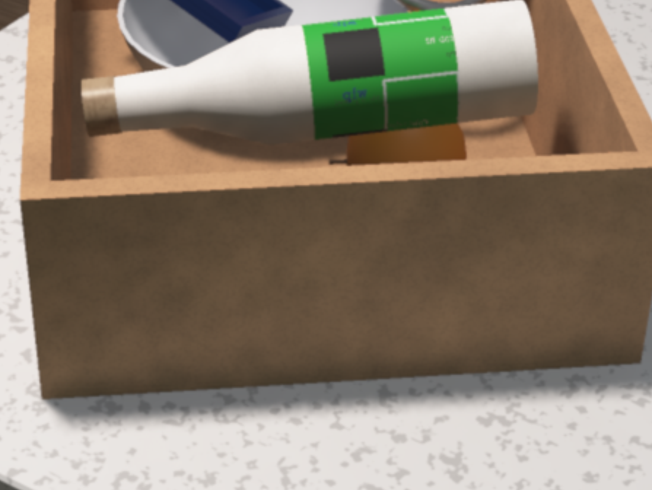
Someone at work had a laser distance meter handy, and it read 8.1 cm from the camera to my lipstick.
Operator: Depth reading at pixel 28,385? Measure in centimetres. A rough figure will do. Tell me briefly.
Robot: I'd estimate 83 cm.
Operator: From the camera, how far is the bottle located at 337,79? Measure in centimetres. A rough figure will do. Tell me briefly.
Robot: Estimated at 85 cm.
